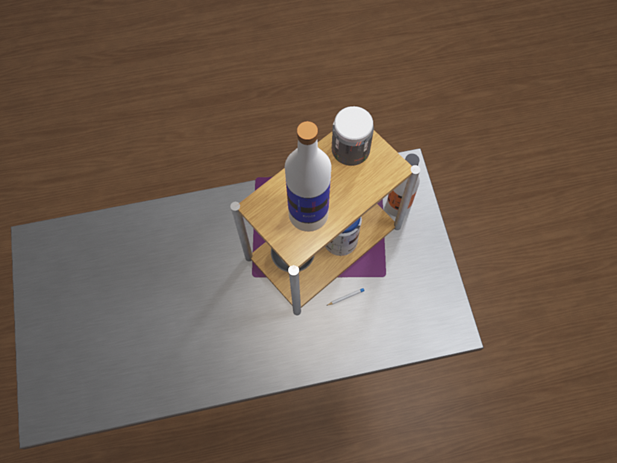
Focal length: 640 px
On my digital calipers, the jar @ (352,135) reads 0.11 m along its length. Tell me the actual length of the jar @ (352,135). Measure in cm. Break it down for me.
Actual span ≈ 11.0 cm, as given
Answer: 11.0 cm
